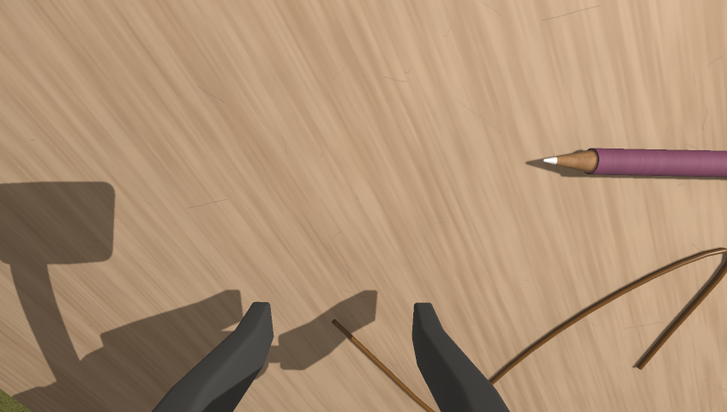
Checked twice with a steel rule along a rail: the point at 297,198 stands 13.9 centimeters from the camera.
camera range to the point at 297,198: 13.9 centimeters
